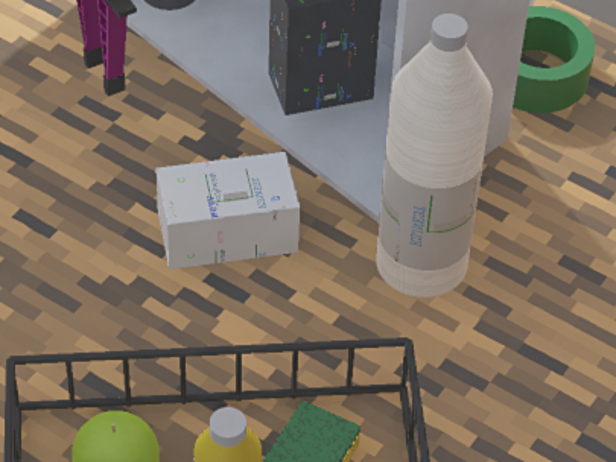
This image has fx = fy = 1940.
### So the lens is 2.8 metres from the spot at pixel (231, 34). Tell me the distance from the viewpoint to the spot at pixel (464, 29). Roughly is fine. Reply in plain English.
The depth is 2.2 metres.

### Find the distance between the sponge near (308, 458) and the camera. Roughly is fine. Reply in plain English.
2.3 metres.

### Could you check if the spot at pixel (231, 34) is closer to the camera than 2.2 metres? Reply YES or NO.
NO.

